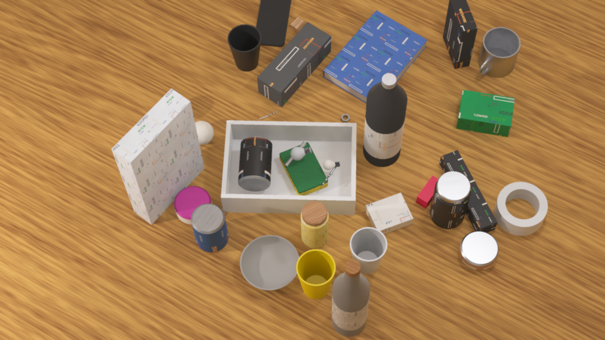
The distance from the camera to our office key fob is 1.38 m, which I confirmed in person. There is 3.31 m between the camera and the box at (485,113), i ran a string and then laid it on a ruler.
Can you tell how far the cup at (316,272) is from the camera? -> 3.12 m.
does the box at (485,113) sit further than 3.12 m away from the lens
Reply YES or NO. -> YES.
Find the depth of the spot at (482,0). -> 3.6 m.
